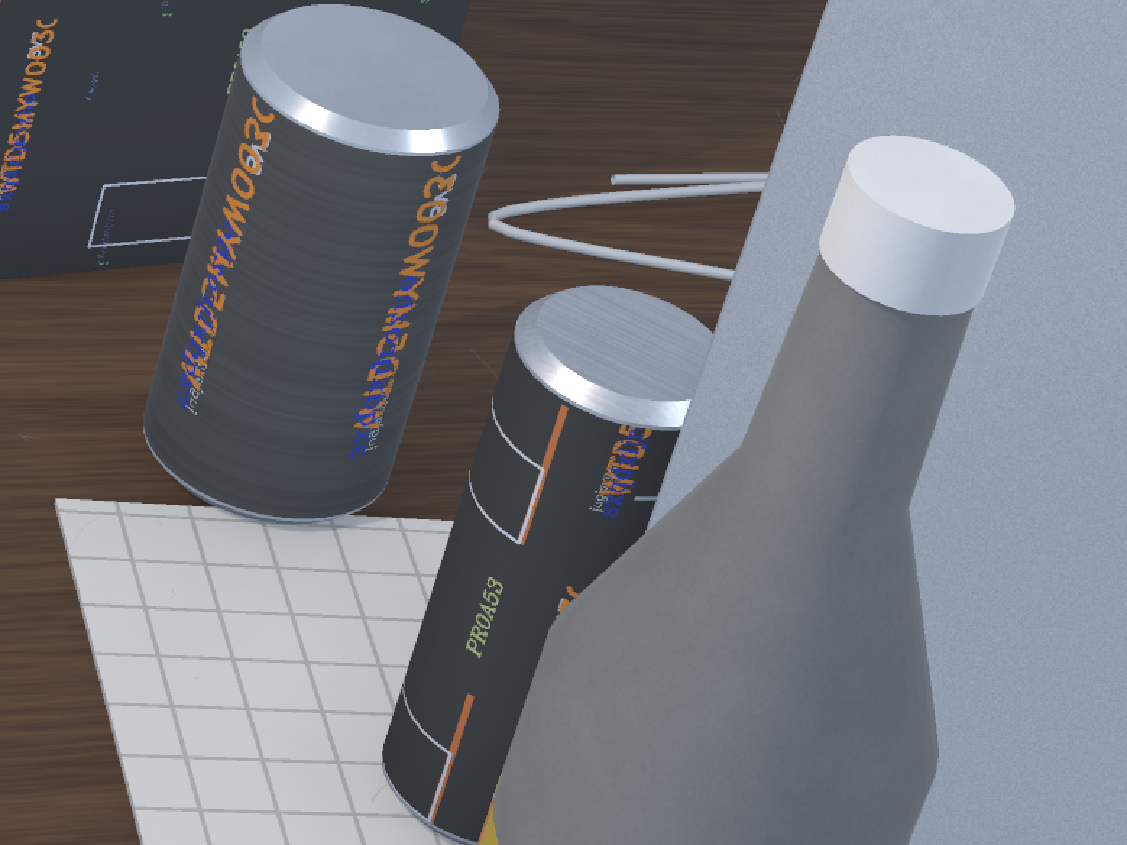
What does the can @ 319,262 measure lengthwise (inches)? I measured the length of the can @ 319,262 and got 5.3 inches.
5.3 inches.
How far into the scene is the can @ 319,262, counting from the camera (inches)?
42.5 inches.
